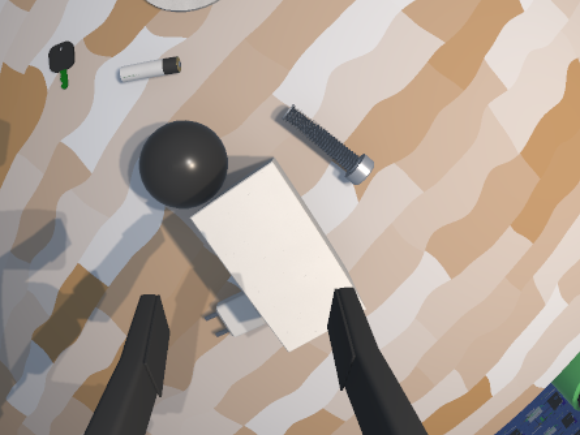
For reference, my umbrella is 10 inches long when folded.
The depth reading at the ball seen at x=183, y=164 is 9.1 inches.
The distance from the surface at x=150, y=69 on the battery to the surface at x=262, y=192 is 5.9 inches.
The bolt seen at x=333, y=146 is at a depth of 11 inches.
